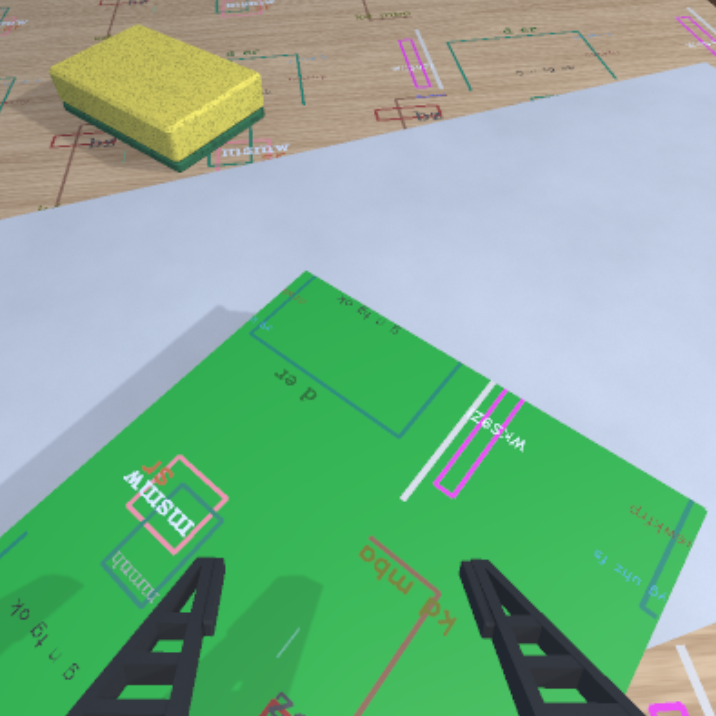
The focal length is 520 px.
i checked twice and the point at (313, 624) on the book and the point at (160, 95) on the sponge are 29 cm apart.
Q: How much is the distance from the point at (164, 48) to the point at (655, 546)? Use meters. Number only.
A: 0.368
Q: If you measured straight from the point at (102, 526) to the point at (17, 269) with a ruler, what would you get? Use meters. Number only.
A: 0.165
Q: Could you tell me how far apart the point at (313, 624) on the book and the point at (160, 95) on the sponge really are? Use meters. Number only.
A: 0.29
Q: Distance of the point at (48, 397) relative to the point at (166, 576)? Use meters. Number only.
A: 0.108
